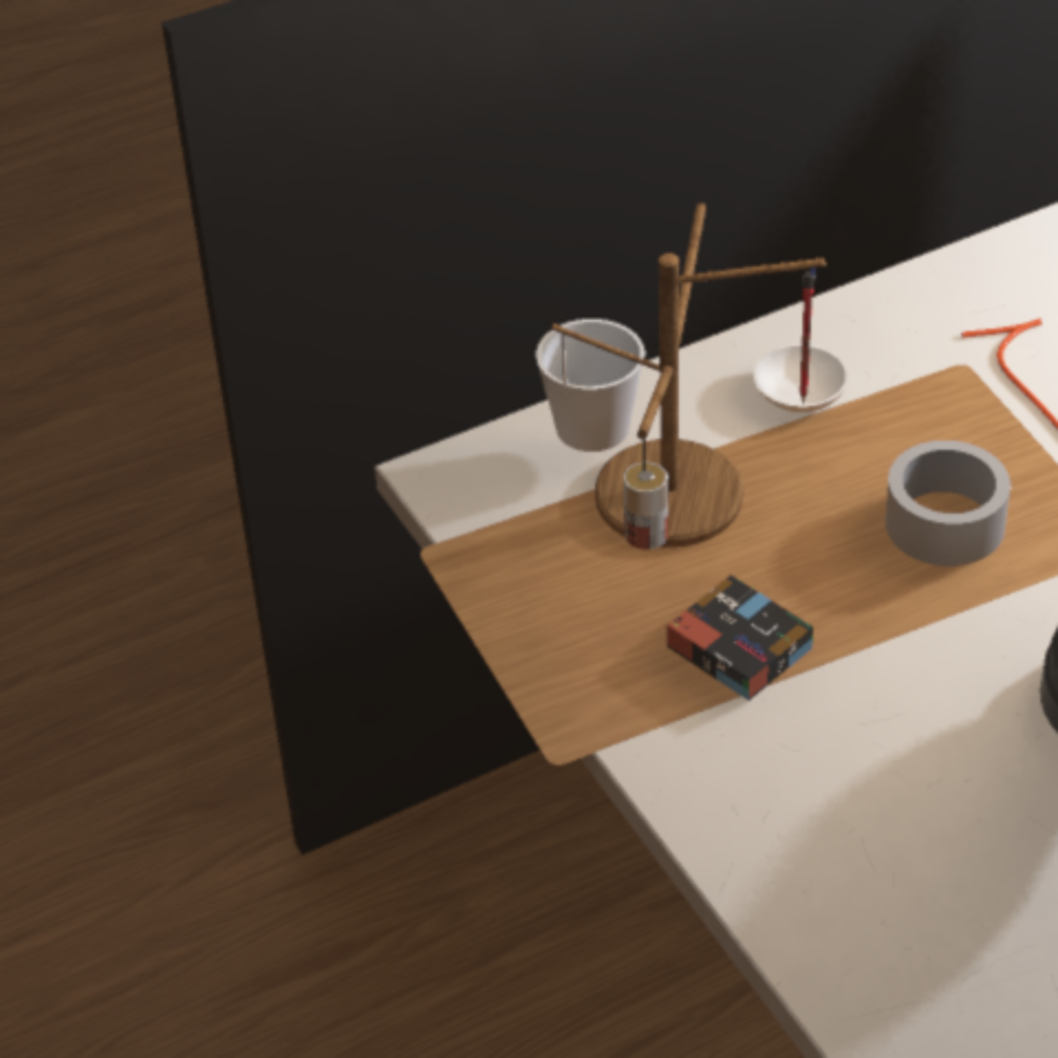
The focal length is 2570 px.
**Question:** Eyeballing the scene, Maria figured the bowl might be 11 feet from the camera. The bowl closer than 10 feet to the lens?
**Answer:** Yes

